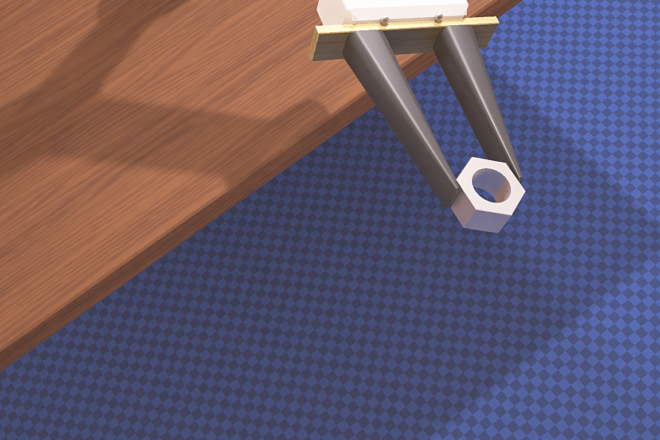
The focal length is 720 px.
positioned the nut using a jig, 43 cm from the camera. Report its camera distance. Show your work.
Distance from the camera ~ 43.0 cm, as given
There's nothing to calculate: the depth is 43.0 cm.
